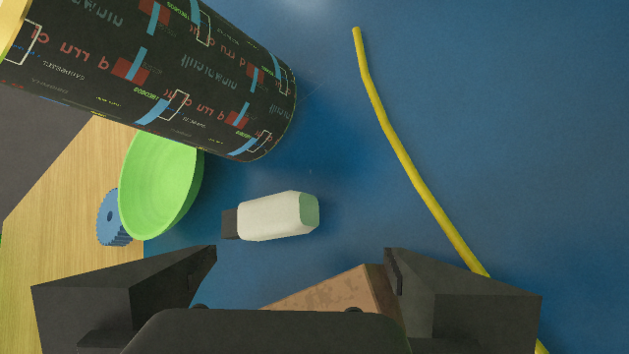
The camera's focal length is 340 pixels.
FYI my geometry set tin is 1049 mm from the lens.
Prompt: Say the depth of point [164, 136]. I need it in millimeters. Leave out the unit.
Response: 161

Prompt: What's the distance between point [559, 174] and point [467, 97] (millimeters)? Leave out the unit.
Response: 44

